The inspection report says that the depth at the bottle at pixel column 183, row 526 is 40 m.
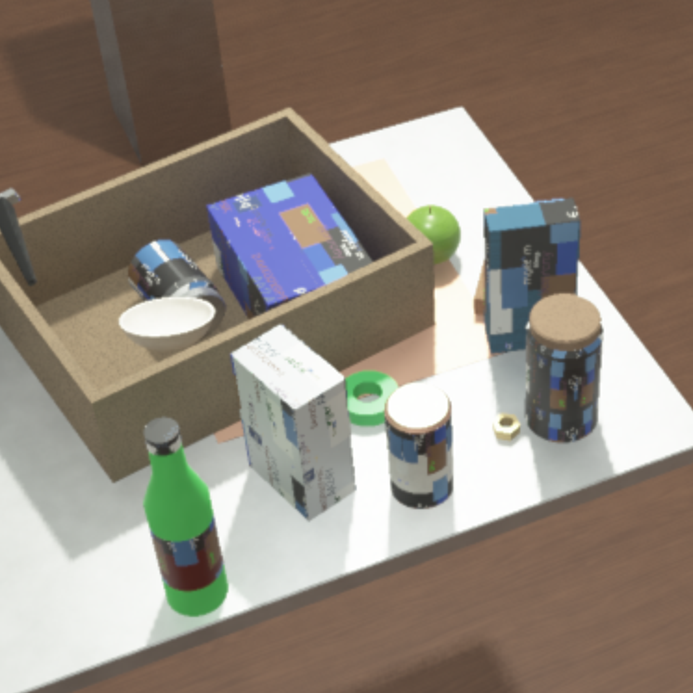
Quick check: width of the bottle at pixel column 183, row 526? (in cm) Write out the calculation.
40 m can't be right, so I'll go by the picture.
Distance from the camera ≈ 144.3 cm
Opposite edges: (149, 523), (213, 509)
Size in the image = sqrt((213 - 149)^2 + (523 - 509)^2) = 66 px
Focal length ≈ 1610 px
Physical size = distance from the camera * size in the image / focal length = 144.3 * 66 / 1610 = 5.9 cm
